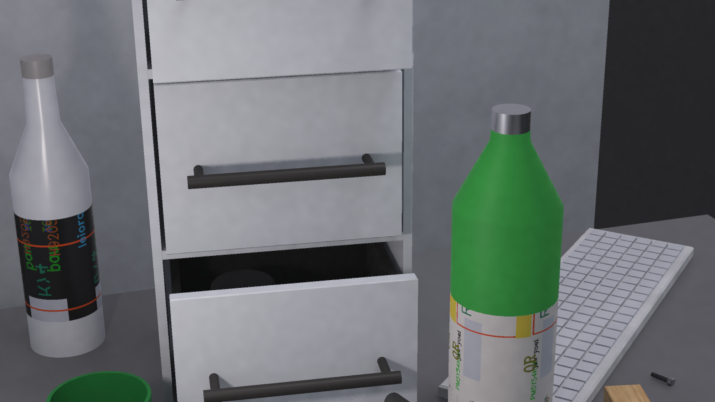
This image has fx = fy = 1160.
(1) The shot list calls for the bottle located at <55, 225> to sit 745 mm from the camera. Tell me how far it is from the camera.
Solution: Roughly 1122 mm.
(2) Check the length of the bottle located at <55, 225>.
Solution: Somewhere around 306 mm.
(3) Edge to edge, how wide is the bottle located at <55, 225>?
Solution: Maybe 75 mm.
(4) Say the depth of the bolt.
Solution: The depth is 1112 mm.
